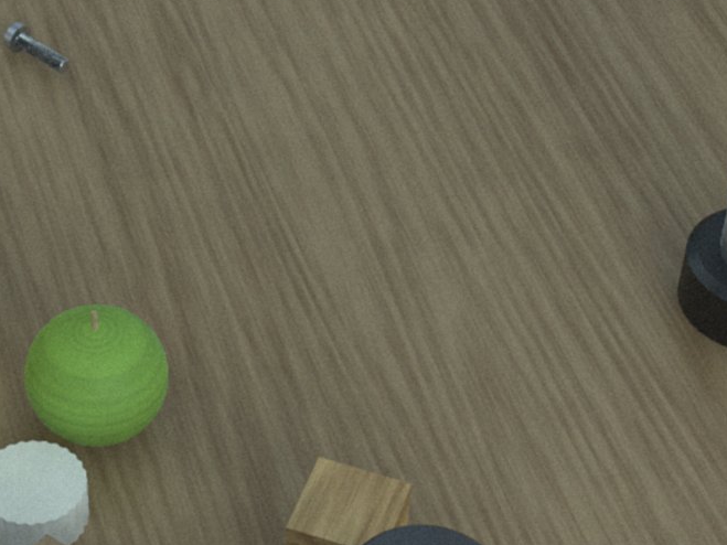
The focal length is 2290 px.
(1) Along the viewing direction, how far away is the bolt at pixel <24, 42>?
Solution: Roughly 117.6 cm.
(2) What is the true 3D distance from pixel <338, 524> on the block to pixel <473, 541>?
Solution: Roughly 9.2 cm.
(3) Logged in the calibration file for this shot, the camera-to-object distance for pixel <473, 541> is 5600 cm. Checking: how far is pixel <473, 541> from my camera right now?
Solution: It looks closer to 84.4 cm, so I'd double-check that 5600 cm.
